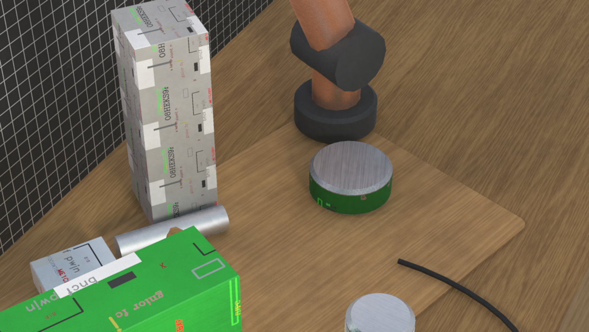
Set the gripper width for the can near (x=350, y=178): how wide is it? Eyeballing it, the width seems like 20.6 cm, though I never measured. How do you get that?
Distance ≈ 110.1 cm
Opposite edges: (309, 178), (391, 178)
Size in pixels = 391 − 309 = 82 px
Focal length ≈ 1090 px
Physical size = distance × size in pixels / focal length = 110.1 × 82 / 1090 = 8.3 cm
